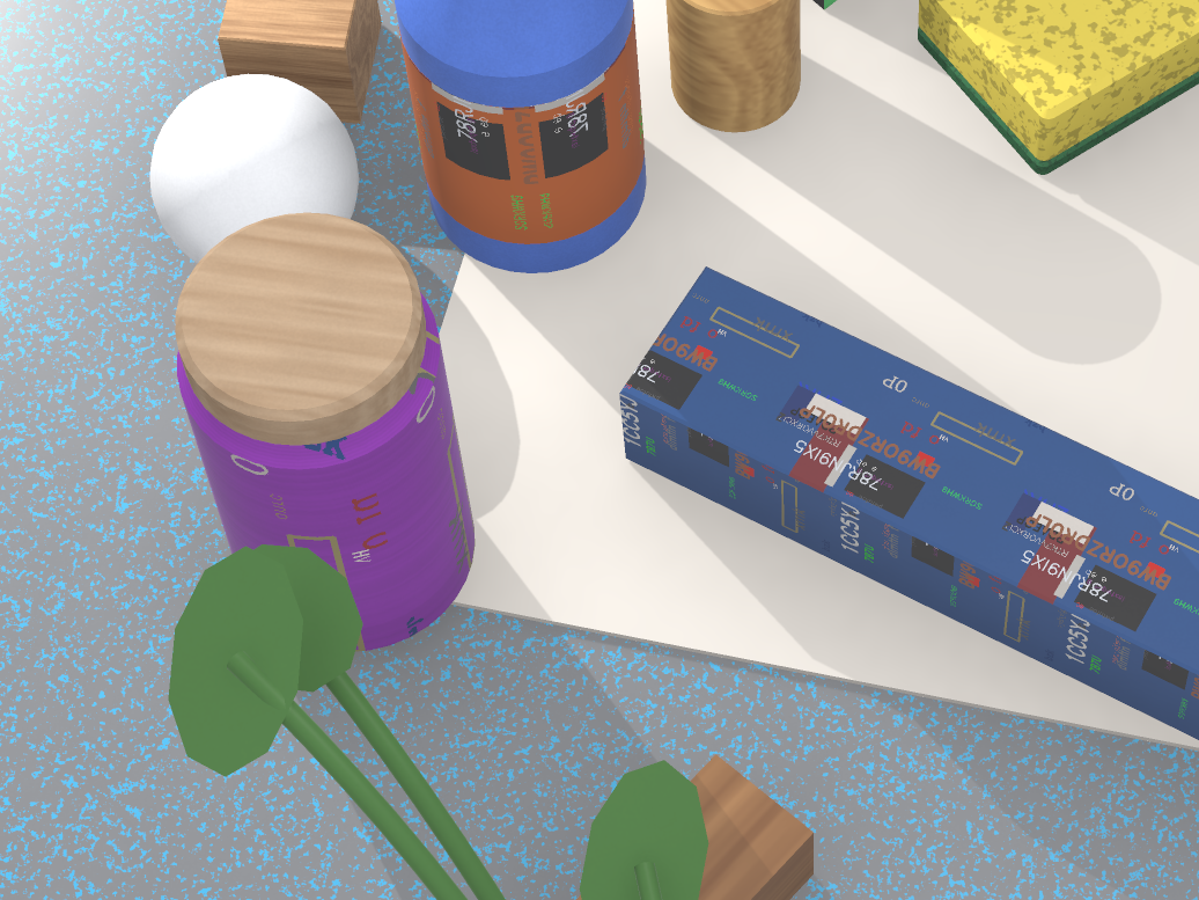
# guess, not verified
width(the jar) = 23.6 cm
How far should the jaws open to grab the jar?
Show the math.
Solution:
Distance ~ 81.8 cm
Edge pixels: (204, 463), (451, 401)
Span in pixels = sqrt((451 - 204)**2 + (463 - 401)**2) = 255 px
Focal length ~ 3380 px
Physical span = distance * span in pixels / focal length = 81.8 * 255 / 3380 = 6.2 cm
